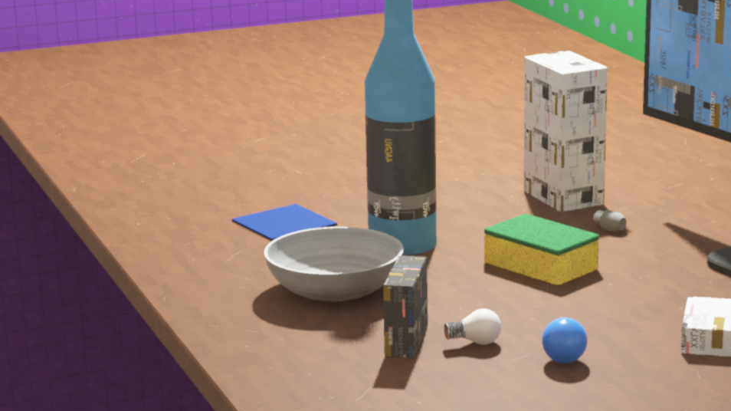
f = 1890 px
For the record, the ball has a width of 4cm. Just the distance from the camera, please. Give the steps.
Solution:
Physical size ≈ 4.0 cm (your figure)
Edges: (548, 324), (580, 356)
Size in the image = √((580 − 548)² + (356 − 324)²) = 45 px
Depth = focal length × physical size / size in the image = 1890 × 4.0 / 45 = 168.0 cm
